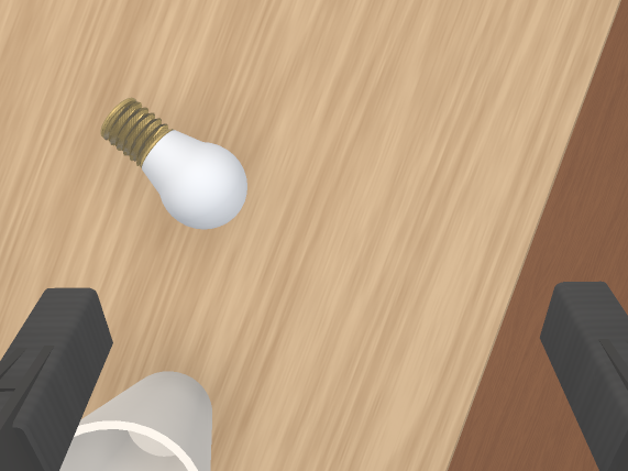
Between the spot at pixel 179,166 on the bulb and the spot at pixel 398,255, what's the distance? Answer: 12.9 centimeters
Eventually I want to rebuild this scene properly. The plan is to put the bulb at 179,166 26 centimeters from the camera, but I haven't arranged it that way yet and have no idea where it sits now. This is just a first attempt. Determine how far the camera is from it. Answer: 26.2 centimeters
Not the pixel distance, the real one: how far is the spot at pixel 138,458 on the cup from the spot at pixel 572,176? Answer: 110 centimeters
